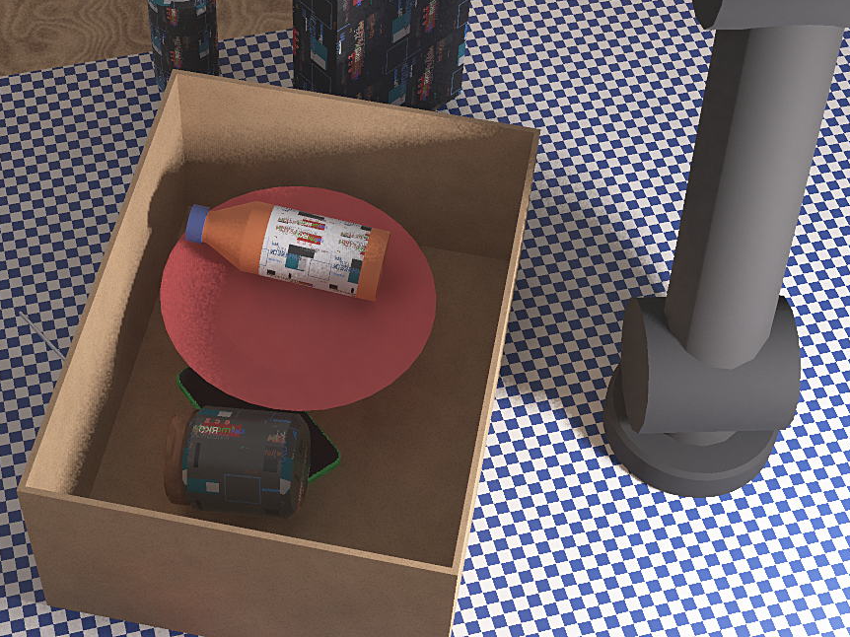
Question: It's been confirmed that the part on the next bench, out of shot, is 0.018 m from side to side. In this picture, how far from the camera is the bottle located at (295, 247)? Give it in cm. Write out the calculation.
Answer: True size ≈ 5.5 cm
Edge pixels: (277, 278), (293, 210)
Apparent size = √((293 − 277)² + (278 − 210)²) = 70 px
Focal length ≈ 1720 px
Depth = focal length × true size / apparent size = 1720 × 5.5 / 70 = 135.1 cm
